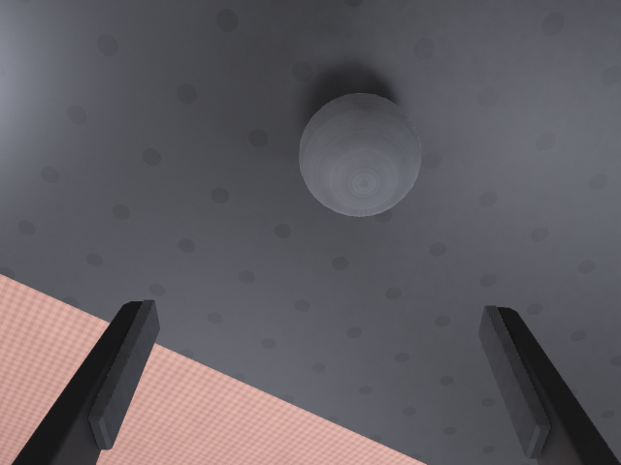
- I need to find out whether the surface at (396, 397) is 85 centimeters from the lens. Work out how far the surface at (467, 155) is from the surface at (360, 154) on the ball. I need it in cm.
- approximately 6.4 cm
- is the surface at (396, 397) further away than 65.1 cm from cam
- nope
